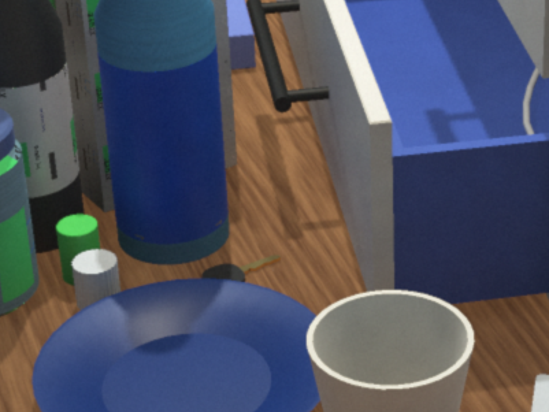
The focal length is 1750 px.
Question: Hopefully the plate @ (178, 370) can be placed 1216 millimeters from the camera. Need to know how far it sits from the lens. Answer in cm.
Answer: 97.1 cm

